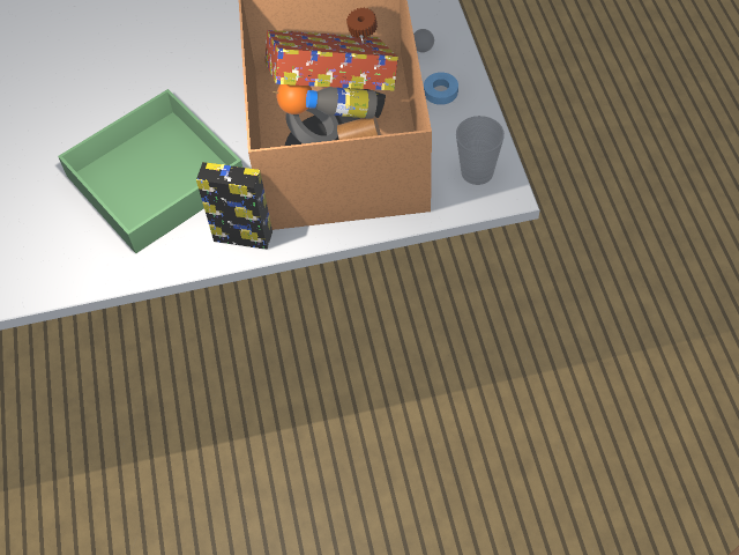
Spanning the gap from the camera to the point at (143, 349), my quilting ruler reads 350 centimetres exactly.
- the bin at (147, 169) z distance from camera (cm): 275
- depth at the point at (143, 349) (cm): 350
